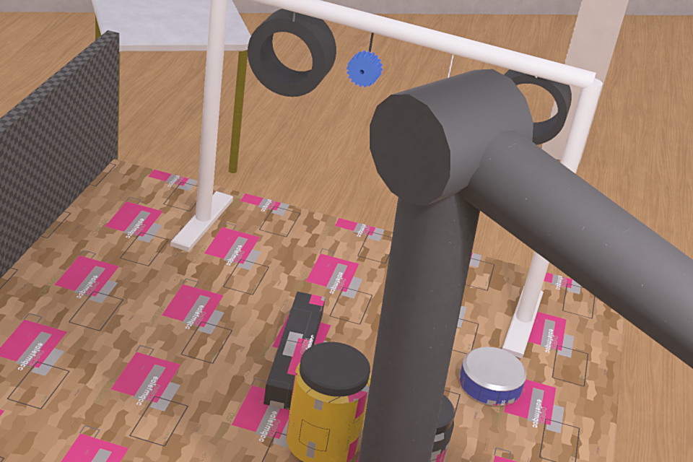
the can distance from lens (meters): 1.4
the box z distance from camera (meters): 1.39
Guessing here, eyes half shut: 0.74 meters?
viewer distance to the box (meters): 1.39
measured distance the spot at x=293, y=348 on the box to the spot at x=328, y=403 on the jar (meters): 0.19
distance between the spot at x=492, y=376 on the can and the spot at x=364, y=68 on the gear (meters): 0.44
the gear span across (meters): 0.04
